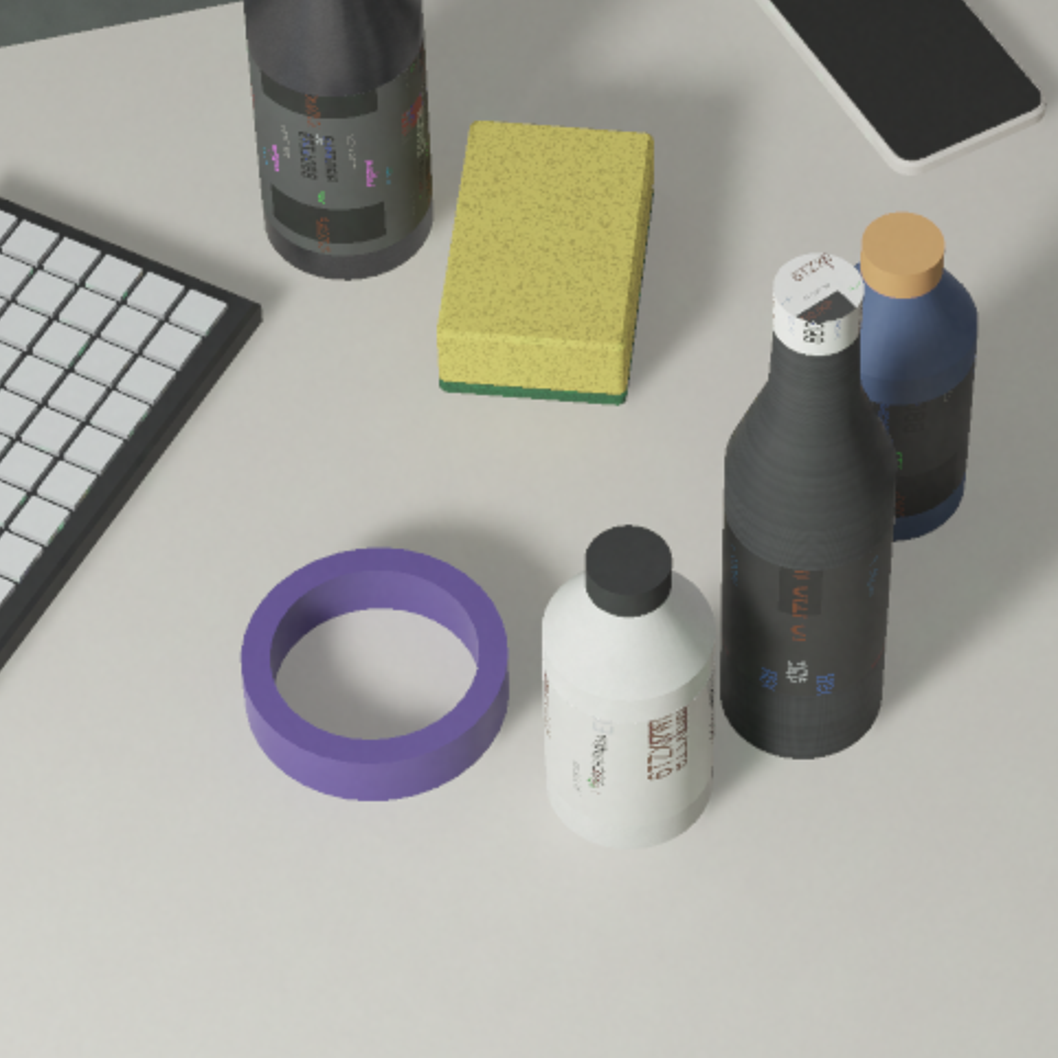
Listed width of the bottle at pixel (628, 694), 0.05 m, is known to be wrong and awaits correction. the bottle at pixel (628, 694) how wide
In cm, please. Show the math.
Depth ~ 167.0 cm
Opposite edges: (543, 687), (714, 687)
Apparent size = 714 - 543 = 171 px
Focal length ~ 4810 px
Physical size = depth * apparent size / focal length = 167.0 * 171 / 4810 = 5.9 cm
